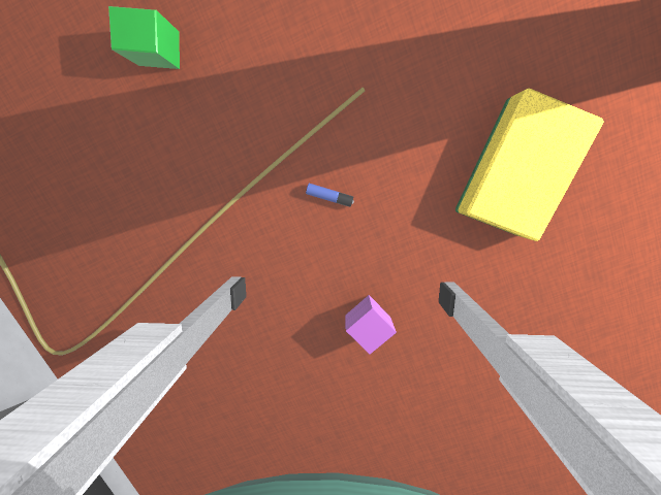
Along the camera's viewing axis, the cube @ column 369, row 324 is 27 centimeters out.
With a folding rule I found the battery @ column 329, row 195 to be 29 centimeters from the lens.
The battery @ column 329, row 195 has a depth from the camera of 29 centimeters.
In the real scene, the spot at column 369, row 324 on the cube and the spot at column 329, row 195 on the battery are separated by 13 centimeters, point to point.
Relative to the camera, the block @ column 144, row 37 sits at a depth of 24 centimeters.
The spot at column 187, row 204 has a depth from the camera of 31 centimeters.
